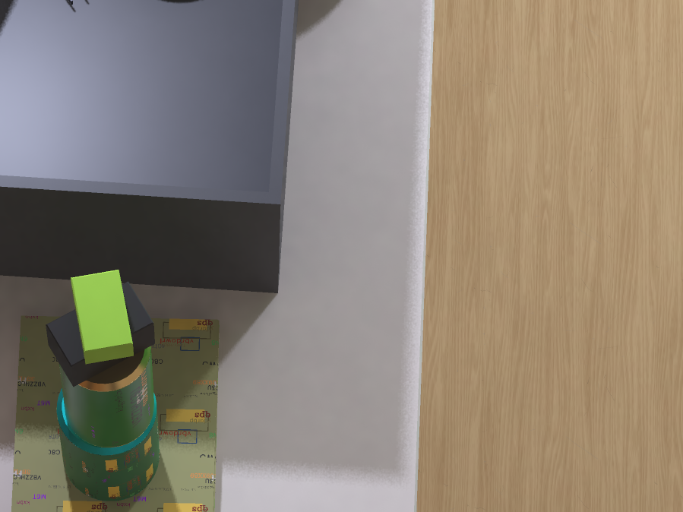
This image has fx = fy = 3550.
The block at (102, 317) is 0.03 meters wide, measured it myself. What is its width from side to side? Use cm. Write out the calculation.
True size ≈ 3.0 cm (given)
No estimate is needed, so the answer is 3.0 cm.
